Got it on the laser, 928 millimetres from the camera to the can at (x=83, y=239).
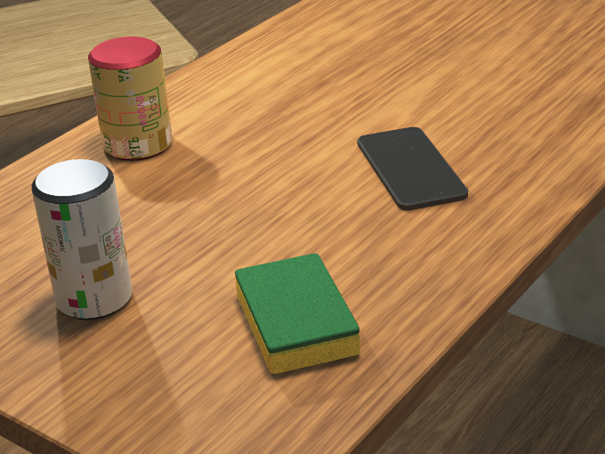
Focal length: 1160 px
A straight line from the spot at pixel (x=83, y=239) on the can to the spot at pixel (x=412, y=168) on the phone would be 363 millimetres long.
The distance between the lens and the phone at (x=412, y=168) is 1144 millimetres.
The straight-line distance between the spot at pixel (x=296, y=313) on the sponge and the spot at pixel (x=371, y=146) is 314 millimetres.
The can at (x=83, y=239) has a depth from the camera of 928 millimetres.
